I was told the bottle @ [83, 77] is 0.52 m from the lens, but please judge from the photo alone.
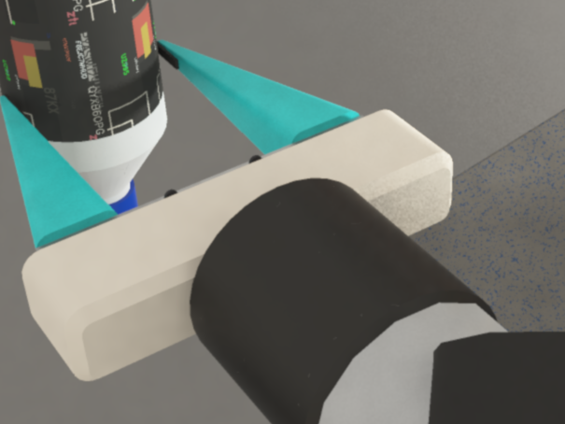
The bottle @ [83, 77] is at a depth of 0.496 m.
